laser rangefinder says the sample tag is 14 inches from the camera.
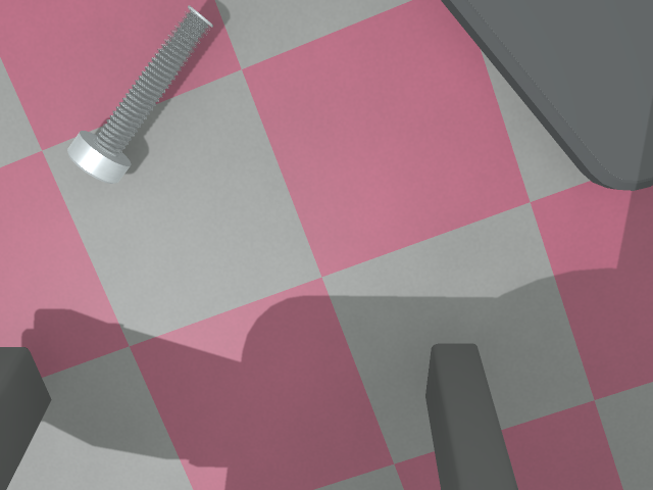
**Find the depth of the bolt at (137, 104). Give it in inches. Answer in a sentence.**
Relative to the camera, the bolt at (137, 104) sits at a depth of 4.4 inches.

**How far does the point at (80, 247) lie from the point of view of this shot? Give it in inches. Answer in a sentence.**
The point at (80, 247) has a depth from the camera of 4.9 inches.

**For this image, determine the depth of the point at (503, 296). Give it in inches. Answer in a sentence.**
The distance from the camera to the point at (503, 296) is 4.8 inches.

